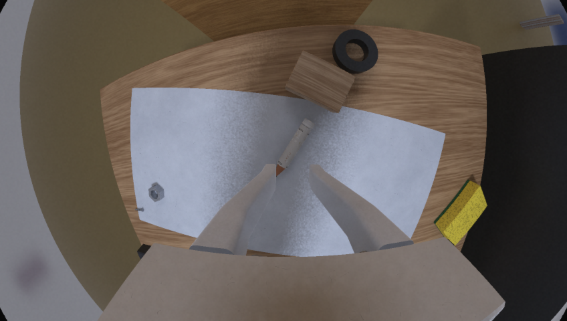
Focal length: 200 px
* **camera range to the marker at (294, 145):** 0.255 m.
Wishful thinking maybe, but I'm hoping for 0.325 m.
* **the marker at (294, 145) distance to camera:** 0.255 m.
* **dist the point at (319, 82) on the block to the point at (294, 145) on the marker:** 0.086 m.
